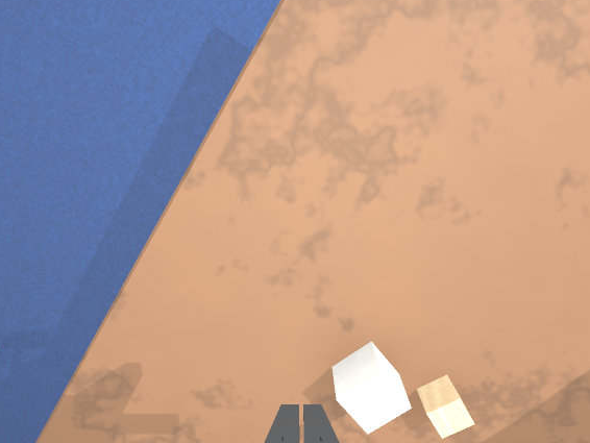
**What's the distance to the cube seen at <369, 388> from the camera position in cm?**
23.7 cm

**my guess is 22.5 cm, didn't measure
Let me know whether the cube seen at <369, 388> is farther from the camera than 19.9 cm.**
Yes

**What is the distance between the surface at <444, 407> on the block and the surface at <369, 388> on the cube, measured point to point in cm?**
5.3 cm

